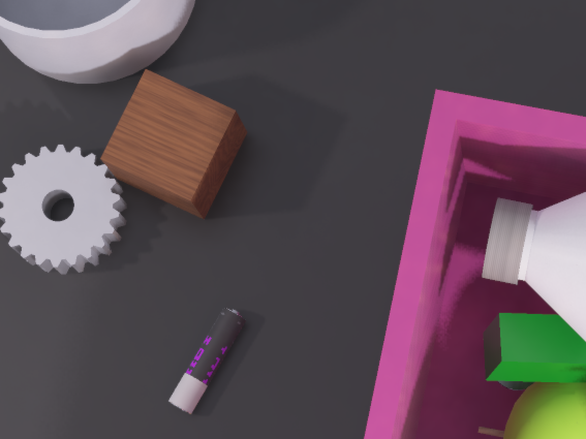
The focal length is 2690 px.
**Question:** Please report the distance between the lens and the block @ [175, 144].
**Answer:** roughly 1.06 meters

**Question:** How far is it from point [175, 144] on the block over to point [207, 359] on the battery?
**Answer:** roughly 0.09 meters

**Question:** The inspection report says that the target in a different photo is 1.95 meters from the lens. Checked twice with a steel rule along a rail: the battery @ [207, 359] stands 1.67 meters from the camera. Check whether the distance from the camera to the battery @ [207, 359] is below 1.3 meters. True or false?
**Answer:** false

